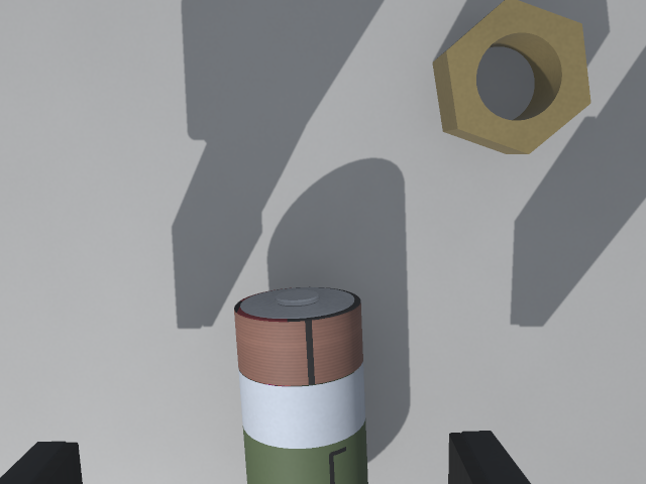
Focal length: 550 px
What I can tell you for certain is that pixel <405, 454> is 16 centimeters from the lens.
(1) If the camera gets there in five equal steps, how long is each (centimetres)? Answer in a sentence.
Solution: That comes to 3.2 centimeters.
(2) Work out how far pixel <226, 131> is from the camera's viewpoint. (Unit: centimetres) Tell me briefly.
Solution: 14.6 centimeters.
